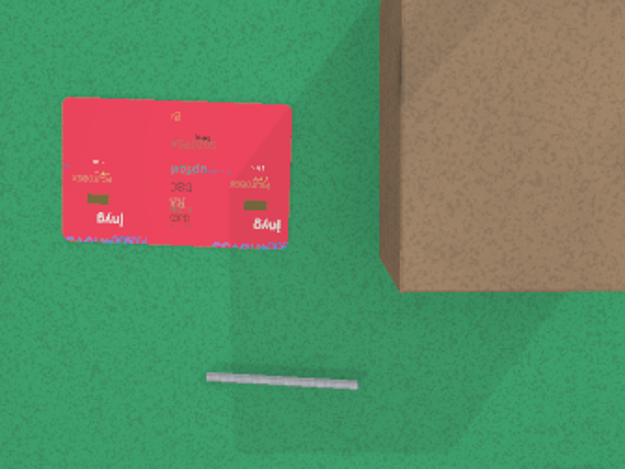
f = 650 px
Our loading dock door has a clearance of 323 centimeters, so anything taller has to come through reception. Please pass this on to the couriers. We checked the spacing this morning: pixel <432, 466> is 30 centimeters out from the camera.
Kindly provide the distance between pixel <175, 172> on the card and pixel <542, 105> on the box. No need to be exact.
15 centimeters
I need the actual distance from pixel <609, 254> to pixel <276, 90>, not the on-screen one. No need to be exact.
15 centimeters
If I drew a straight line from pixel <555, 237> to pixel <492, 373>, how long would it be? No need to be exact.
10 centimeters
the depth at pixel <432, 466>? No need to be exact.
30 centimeters
